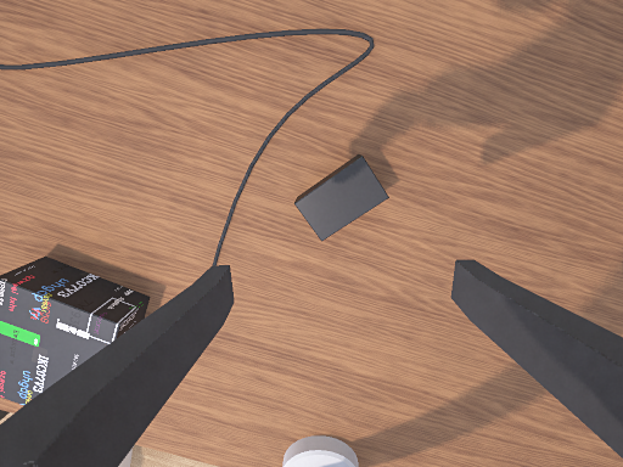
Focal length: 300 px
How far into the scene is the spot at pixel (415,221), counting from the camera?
26.9cm
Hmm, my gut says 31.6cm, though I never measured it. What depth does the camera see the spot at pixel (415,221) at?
26.9cm
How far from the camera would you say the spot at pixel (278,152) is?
25.6cm
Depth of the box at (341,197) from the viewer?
23.5cm
